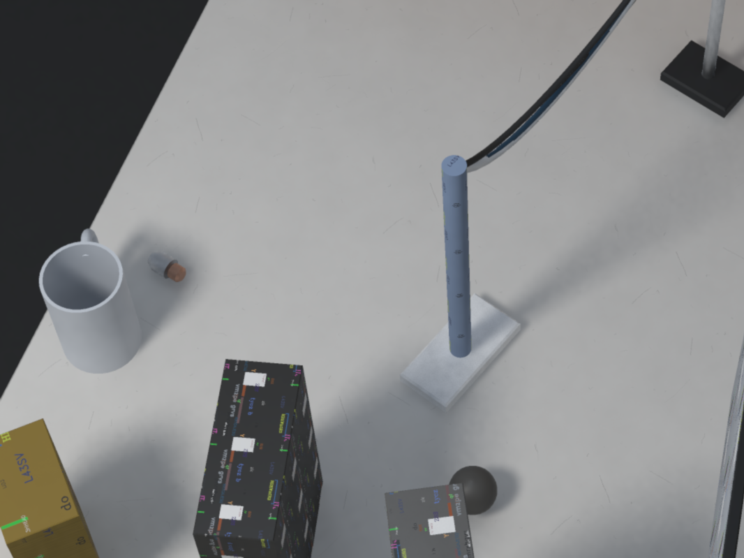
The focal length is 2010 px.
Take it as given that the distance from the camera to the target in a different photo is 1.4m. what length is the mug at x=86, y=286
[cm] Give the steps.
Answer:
Depth ≈ 181.3 cm
Endpoints: (68, 244), (115, 369)
Size in the image = √((115 - 68)² + (369 - 244)²) = 134 px
Real size = depth · size in the image / focal length = 181.3 · 134 / 2010 = 12.1 cm
